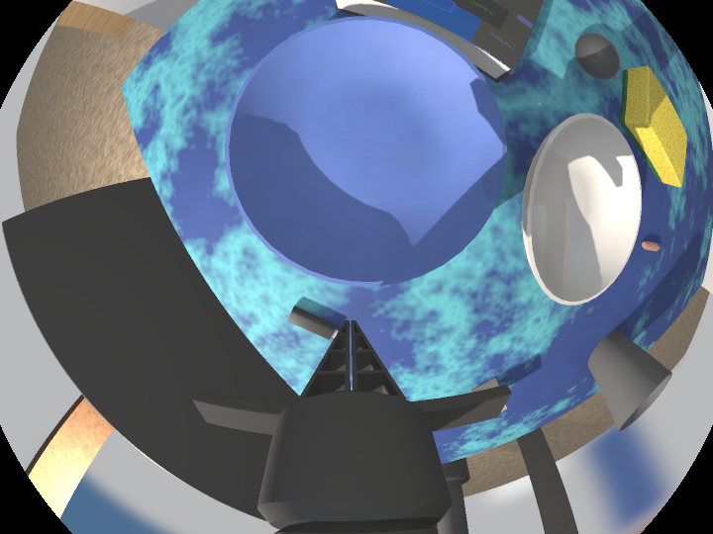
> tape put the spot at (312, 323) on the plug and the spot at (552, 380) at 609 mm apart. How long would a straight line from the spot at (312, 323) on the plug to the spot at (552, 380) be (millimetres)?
609 mm
